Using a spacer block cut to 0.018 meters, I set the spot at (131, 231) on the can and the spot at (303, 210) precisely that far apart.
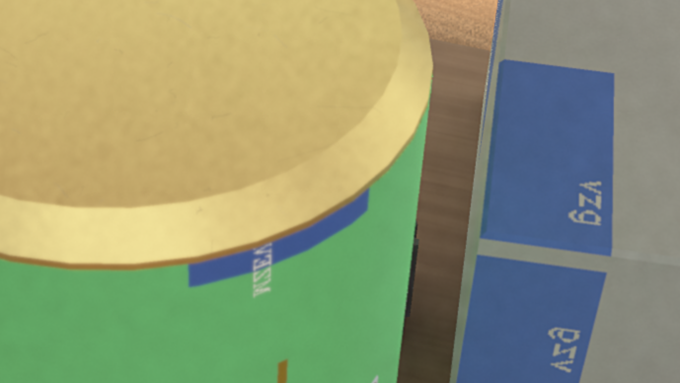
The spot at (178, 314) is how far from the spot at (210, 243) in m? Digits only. 0.01
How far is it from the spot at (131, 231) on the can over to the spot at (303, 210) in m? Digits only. 0.018
